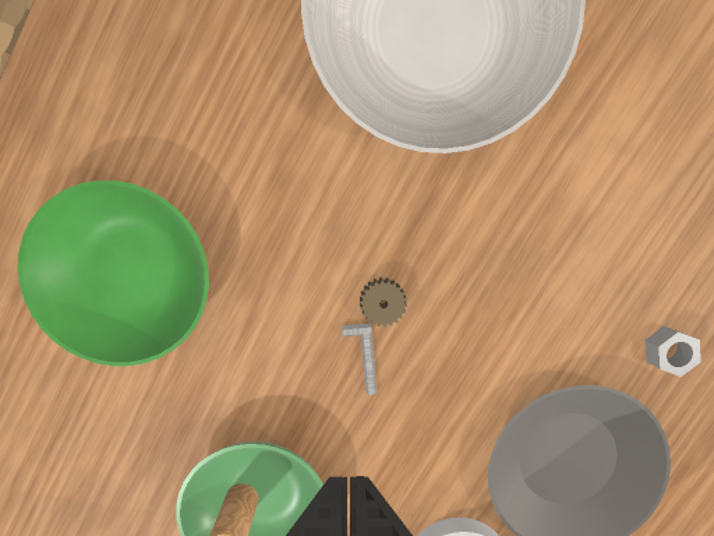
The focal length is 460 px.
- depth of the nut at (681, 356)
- 367 millimetres
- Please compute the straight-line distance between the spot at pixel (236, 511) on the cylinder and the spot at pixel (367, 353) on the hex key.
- 154 millimetres
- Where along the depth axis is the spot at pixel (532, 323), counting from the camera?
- 368 millimetres
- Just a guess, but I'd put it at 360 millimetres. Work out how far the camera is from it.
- 368 millimetres
